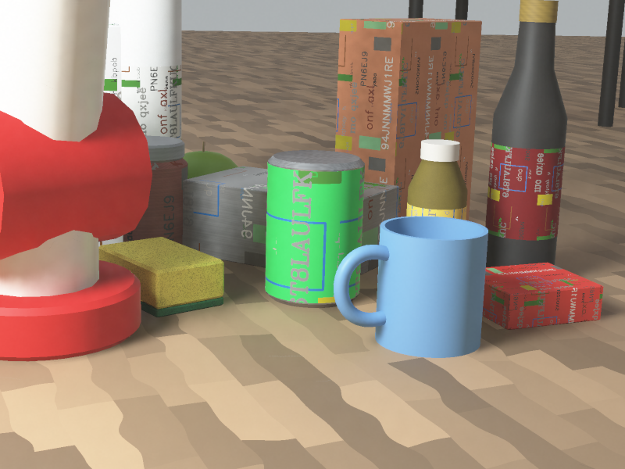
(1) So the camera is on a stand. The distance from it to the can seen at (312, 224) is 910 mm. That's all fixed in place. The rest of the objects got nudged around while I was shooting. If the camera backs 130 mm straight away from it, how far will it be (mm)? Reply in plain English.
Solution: It works out to 1040 mm.
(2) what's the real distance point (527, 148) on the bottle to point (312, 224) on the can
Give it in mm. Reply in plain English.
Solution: The 3D distance between point (527, 148) on the bottle and point (312, 224) on the can comes to 231 mm.
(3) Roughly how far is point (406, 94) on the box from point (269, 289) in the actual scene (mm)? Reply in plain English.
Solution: Taking depth into account, point (406, 94) on the box and point (269, 289) are 299 mm apart.
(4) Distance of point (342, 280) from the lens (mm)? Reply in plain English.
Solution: Point (342, 280) is at a depth of 806 mm.
